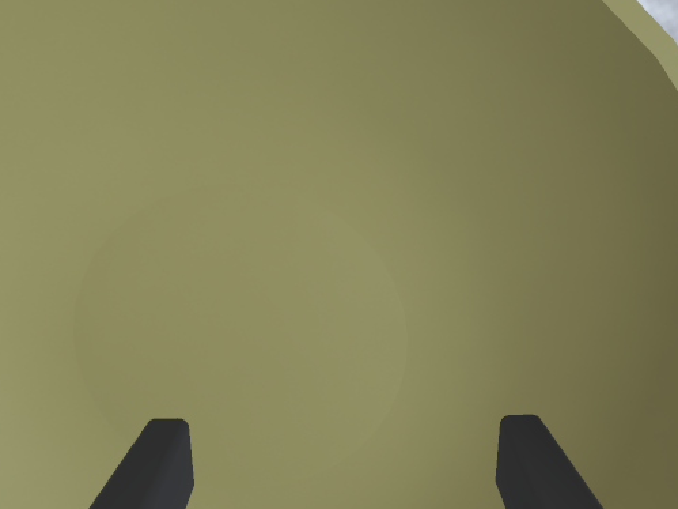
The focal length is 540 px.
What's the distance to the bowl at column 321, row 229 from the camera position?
Depth: 0.122 m.
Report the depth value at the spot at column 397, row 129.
The camera is 0.108 m from the spot at column 397, row 129.
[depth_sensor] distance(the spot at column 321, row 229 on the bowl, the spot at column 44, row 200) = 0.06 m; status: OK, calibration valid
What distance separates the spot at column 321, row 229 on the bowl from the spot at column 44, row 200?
It comes to 0.06 m.
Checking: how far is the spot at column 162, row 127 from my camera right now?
0.112 m from the camera.
